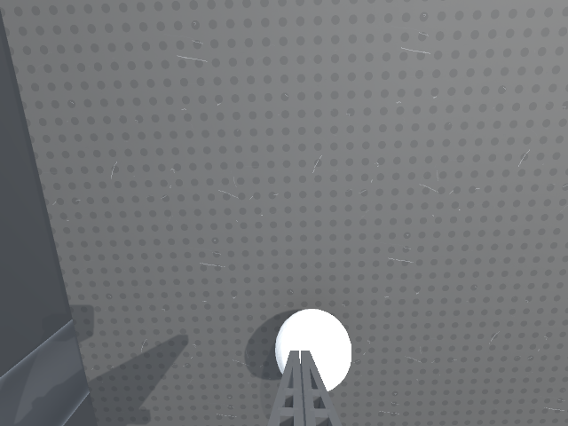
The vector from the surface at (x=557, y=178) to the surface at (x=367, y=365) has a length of 8.3 in.
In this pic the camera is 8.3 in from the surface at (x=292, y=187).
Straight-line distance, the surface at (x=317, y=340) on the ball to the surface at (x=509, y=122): 8.1 in.
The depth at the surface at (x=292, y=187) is 8.3 in.
